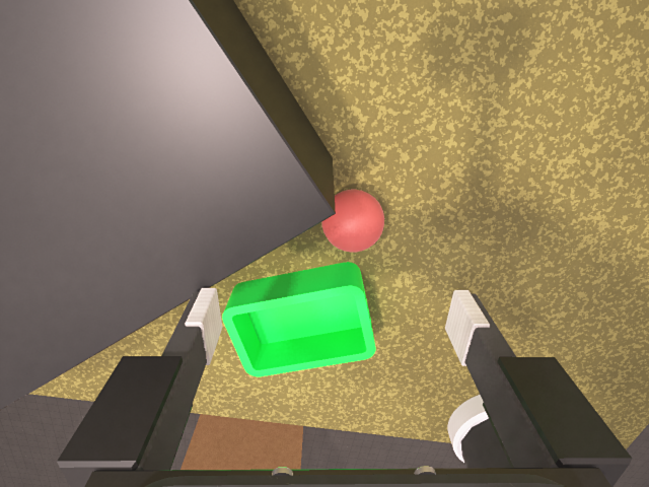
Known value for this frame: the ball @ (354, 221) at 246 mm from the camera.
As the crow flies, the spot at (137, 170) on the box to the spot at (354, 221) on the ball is 136 mm.
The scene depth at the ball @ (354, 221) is 246 mm.
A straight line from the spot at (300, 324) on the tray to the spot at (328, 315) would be 28 mm long.
